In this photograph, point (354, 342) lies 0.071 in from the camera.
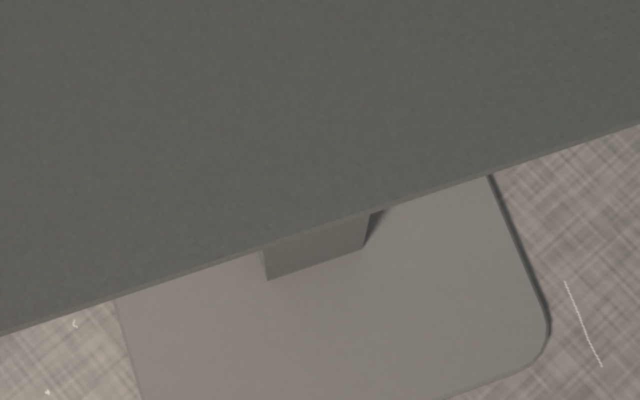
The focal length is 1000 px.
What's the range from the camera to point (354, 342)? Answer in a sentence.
0.071 in can't be right. It looks like about 21.1 in.
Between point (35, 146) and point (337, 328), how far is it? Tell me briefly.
About 11.7 in apart.
